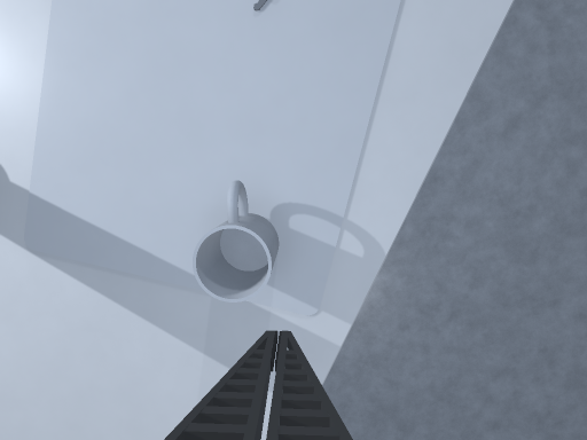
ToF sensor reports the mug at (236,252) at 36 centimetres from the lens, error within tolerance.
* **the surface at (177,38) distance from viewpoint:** 33.4 centimetres
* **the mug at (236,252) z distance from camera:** 36 centimetres
